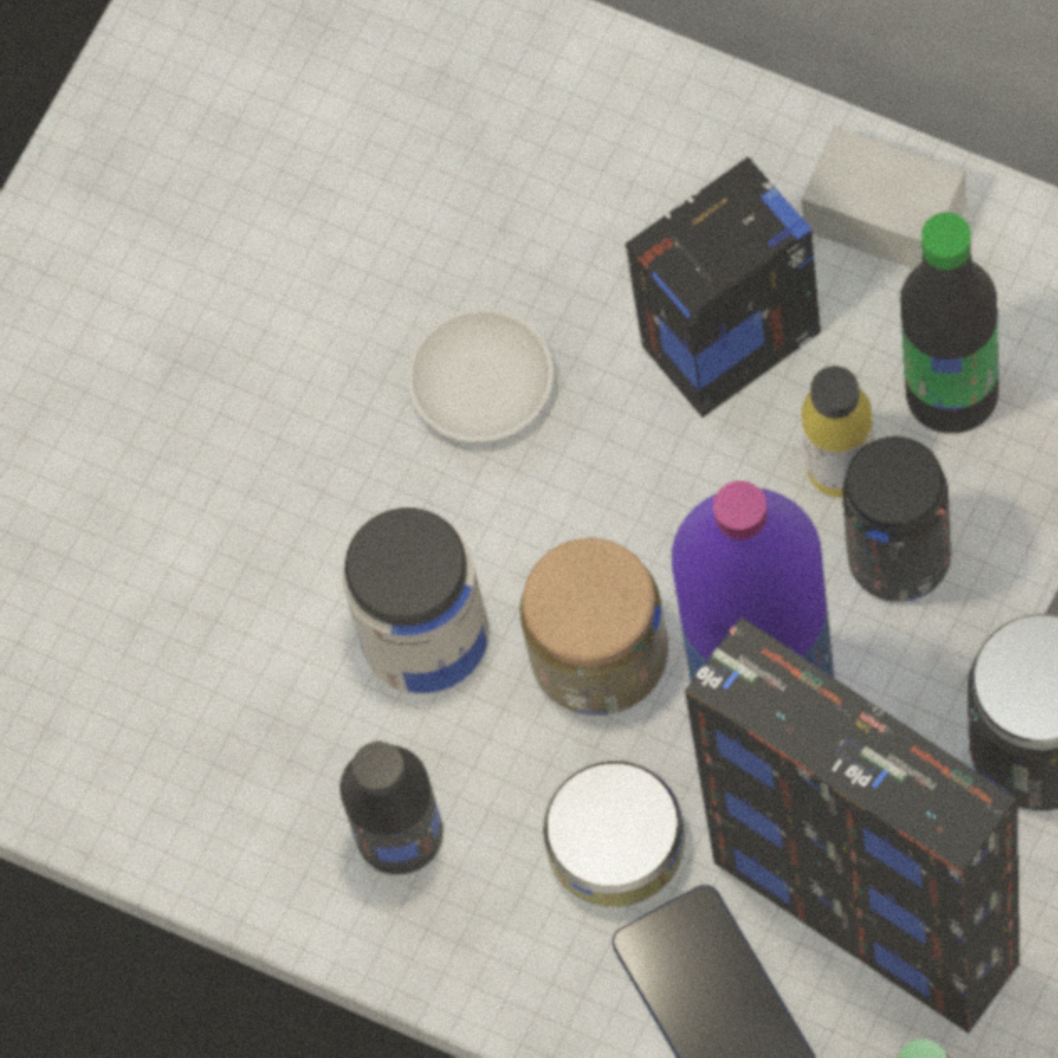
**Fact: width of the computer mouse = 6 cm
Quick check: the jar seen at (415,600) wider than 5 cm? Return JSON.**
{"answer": true}

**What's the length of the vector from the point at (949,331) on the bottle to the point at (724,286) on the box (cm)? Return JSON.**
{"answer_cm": 14}

